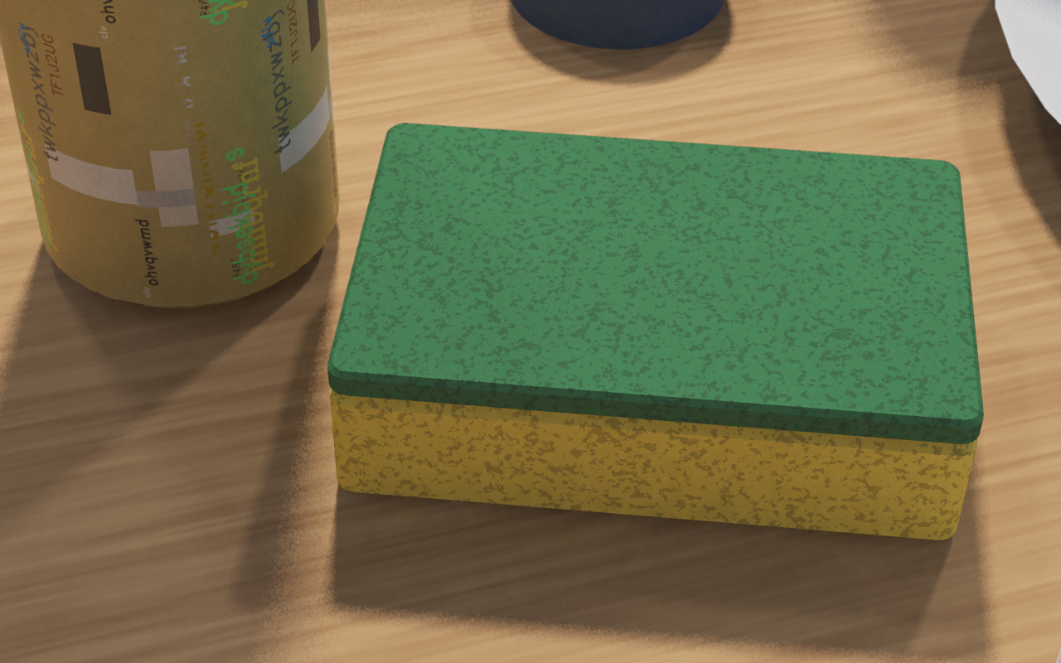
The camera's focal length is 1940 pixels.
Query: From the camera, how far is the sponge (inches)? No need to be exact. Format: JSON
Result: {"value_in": 14}
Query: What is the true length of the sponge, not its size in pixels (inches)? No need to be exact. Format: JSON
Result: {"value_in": 4}
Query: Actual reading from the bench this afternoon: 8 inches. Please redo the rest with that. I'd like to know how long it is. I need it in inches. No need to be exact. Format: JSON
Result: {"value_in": 8}
